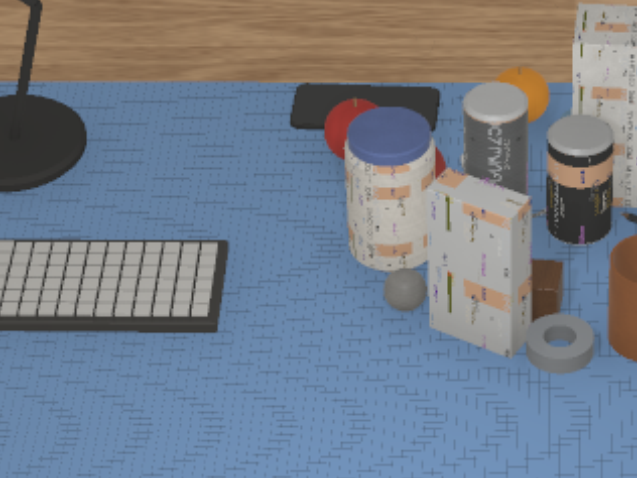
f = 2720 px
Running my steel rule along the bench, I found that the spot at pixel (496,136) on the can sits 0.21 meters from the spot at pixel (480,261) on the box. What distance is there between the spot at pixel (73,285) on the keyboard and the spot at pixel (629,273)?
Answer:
0.56 meters
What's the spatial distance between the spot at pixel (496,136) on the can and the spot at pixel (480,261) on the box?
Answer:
0.21 meters
